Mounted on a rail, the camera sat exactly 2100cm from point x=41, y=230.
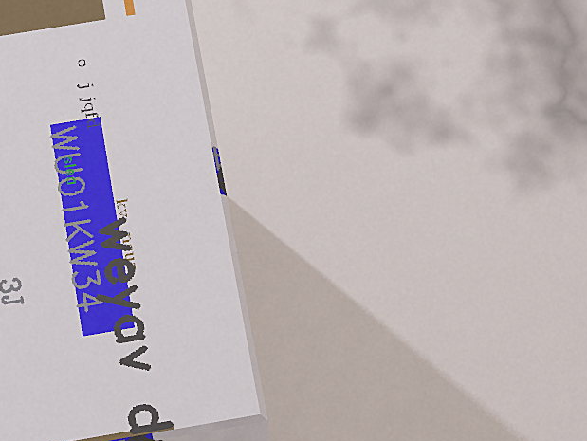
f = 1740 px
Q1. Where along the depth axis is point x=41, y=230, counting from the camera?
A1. I think there's been a mix-up: it looks like 21.6cm, not 2100cm.

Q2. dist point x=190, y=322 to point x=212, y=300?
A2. 0.4cm

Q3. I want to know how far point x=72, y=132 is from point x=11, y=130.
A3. 0.8cm

